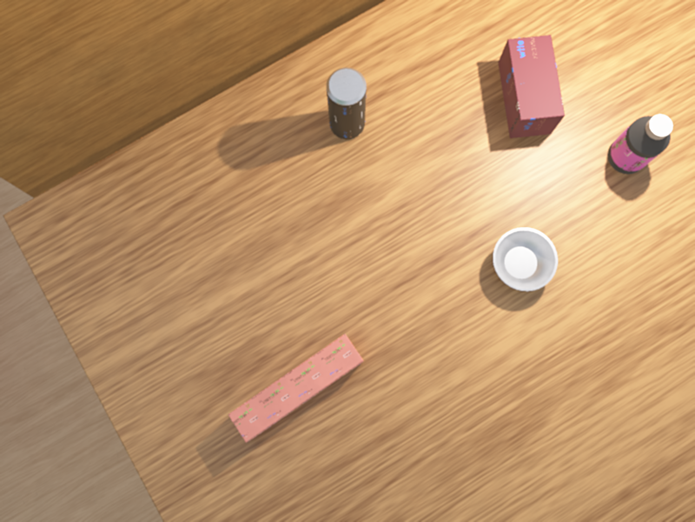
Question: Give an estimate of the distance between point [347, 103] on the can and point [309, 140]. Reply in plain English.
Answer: In the real scene, point [347, 103] on the can and point [309, 140] are separated by 144 mm, point to point.

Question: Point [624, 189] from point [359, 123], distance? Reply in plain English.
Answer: The Euclidean distance from point [624, 189] to point [359, 123] measures 400 mm.

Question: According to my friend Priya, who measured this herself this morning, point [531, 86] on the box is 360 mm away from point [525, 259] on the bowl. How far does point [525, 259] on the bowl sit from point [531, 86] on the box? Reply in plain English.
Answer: The Euclidean distance from point [531, 86] on the box to point [525, 259] on the bowl measures 360 mm.

